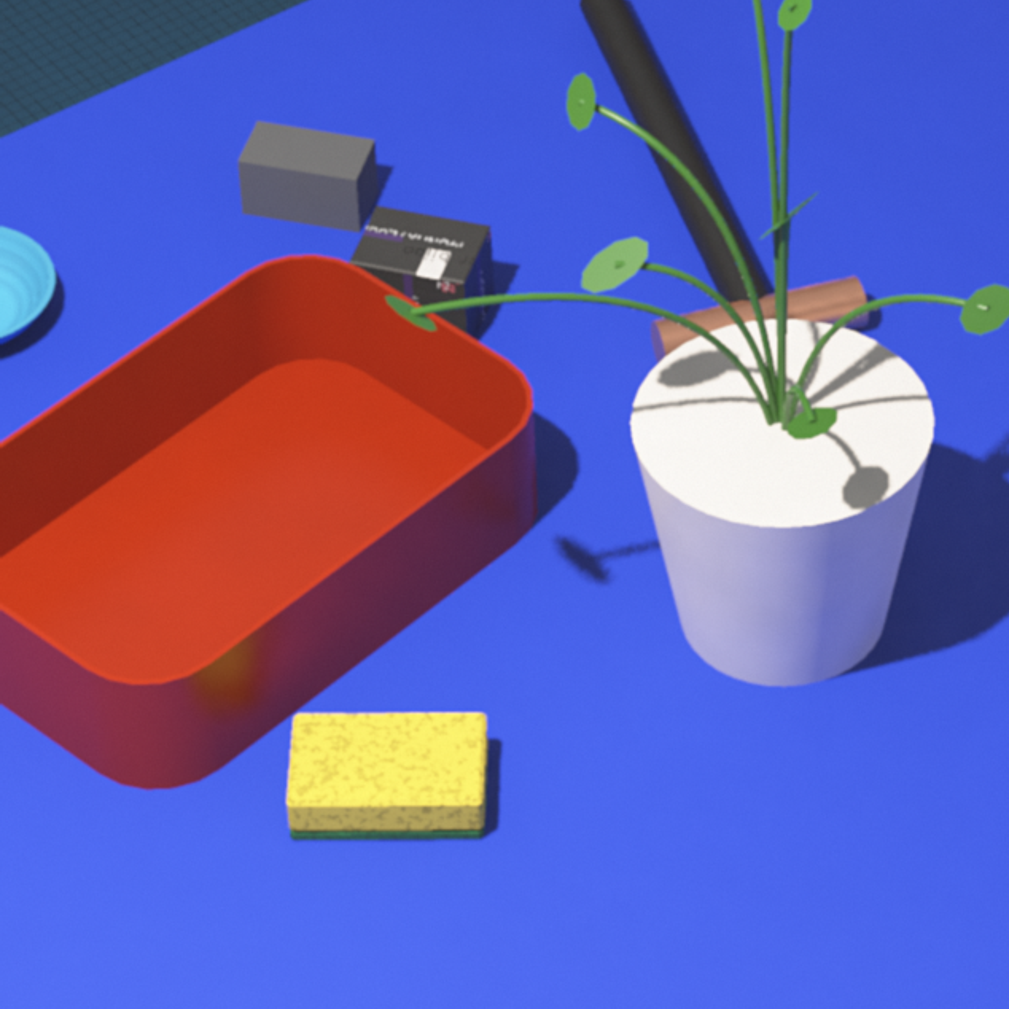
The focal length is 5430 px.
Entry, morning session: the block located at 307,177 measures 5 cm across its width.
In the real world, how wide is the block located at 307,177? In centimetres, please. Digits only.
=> 5
